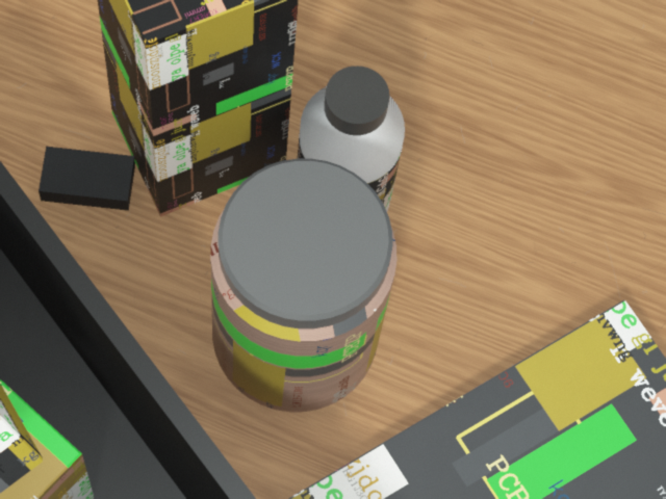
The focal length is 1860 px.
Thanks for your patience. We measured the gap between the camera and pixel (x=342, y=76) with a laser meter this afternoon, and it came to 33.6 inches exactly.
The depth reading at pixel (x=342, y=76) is 33.6 inches.
